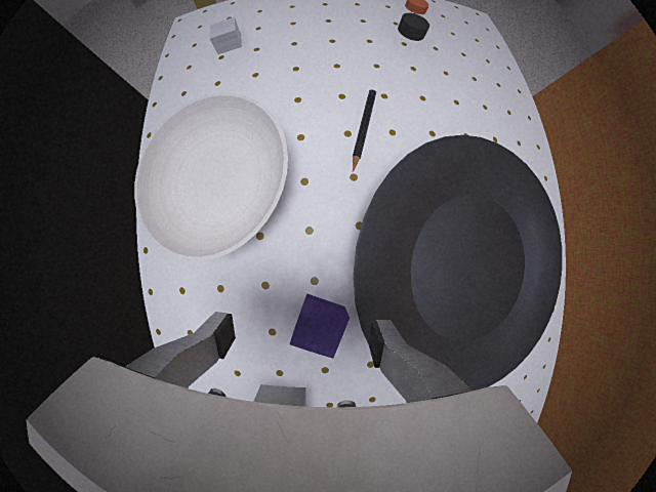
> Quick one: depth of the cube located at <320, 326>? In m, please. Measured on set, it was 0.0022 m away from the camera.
I think there's been a mix-up: it looks like 0.165 m, not 0.0022 m.
